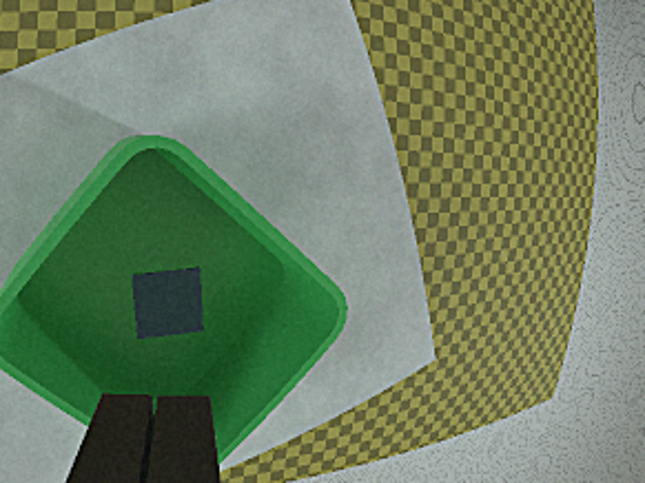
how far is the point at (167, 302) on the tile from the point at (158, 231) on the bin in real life 0.051 meters
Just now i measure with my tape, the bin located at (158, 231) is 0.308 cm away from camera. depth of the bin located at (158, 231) It looks closer to 0.308 meters, so I'd double-check that 0.308 cm.
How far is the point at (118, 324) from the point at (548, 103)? 0.461 meters
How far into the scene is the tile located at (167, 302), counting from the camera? 0.319 meters
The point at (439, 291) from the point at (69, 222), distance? 0.331 meters
